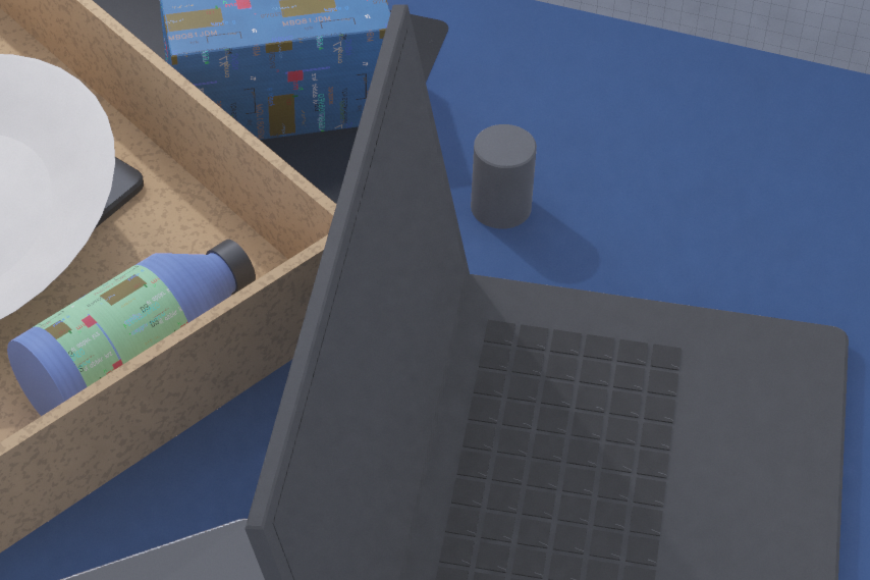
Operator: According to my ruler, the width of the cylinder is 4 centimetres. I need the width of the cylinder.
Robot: 4 centimetres
